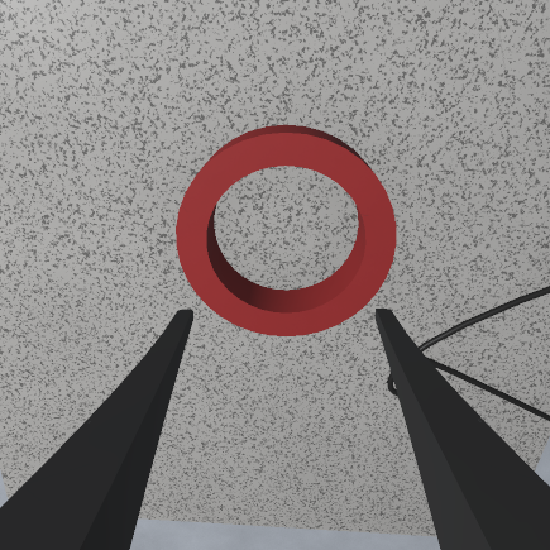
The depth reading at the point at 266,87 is 0.196 meters.
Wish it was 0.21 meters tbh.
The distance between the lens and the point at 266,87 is 0.196 meters.
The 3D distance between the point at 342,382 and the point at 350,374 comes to 0.008 meters.
